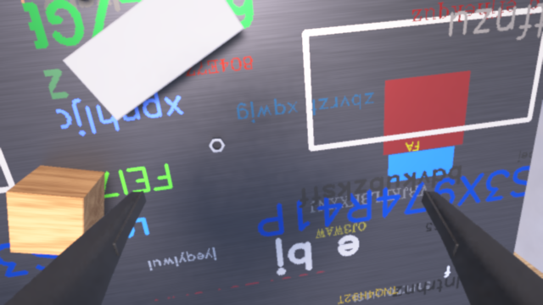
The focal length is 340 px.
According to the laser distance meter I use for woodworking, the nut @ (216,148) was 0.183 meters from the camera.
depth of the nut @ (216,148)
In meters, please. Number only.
0.183
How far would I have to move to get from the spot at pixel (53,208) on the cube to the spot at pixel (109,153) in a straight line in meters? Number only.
0.038
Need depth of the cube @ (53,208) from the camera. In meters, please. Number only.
0.152
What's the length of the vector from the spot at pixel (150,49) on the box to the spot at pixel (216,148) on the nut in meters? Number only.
0.06
